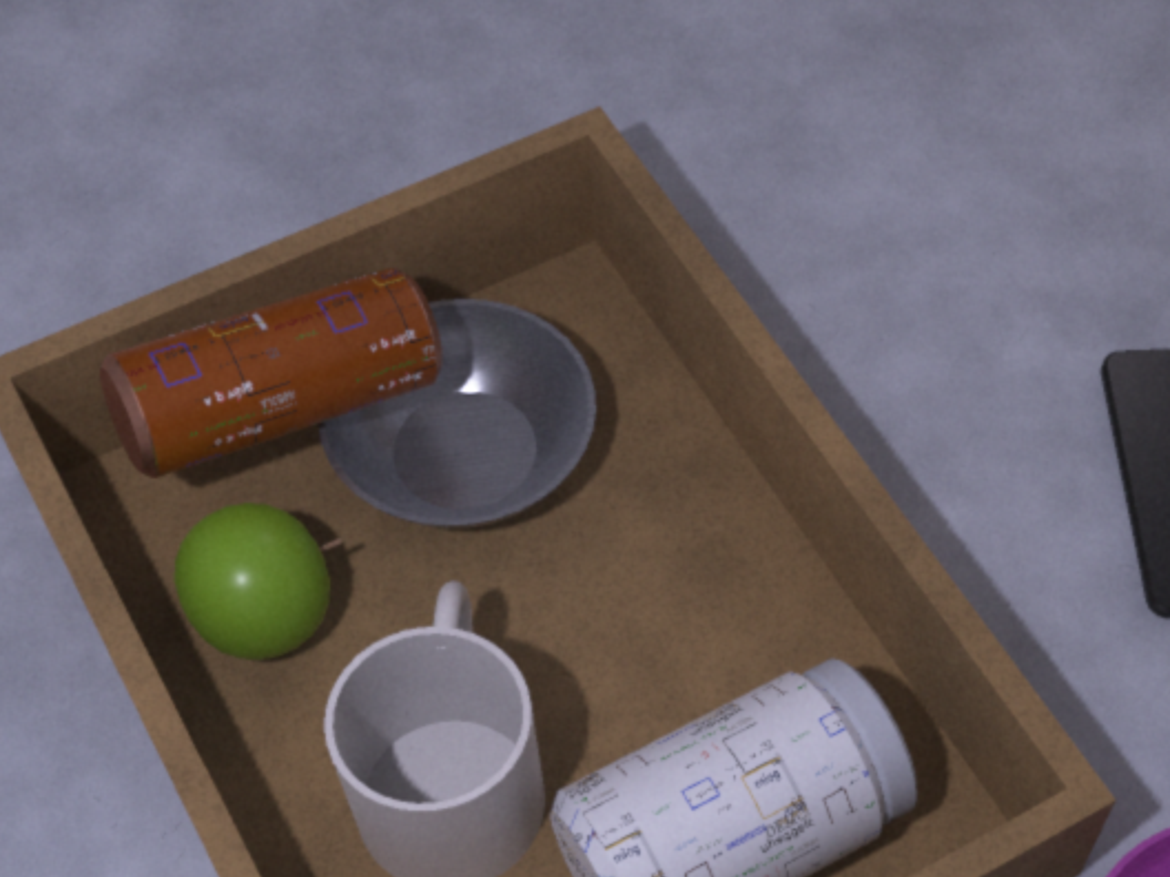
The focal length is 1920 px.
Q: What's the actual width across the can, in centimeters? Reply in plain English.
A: The span of the can from edge to edge is 5.1 centimeters.
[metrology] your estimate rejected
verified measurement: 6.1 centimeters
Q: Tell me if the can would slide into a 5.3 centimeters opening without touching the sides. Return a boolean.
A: false
